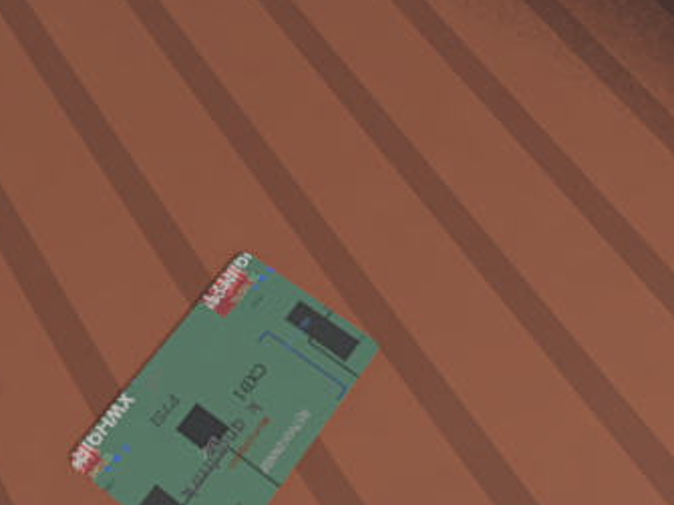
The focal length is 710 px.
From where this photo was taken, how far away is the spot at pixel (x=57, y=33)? 0.26 metres.
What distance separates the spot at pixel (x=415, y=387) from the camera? 0.22 metres.
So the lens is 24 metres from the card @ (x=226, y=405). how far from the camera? 24 metres can't be right. It looks like about 0.21 metres.
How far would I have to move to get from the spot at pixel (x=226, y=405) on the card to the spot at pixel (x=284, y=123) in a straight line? 0.1 metres.
